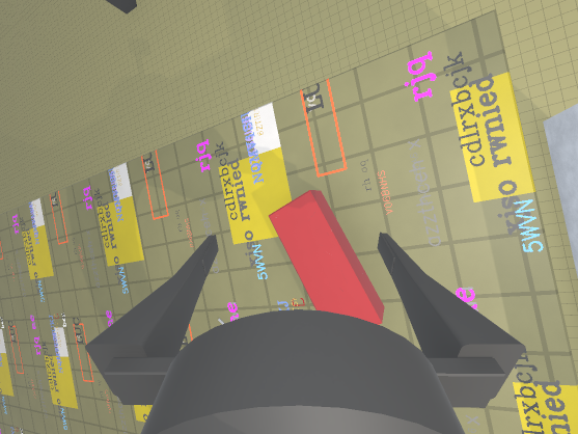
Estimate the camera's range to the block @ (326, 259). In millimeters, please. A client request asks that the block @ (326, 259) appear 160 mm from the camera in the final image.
About 229 mm.
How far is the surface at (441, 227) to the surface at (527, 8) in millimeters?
About 1048 mm.
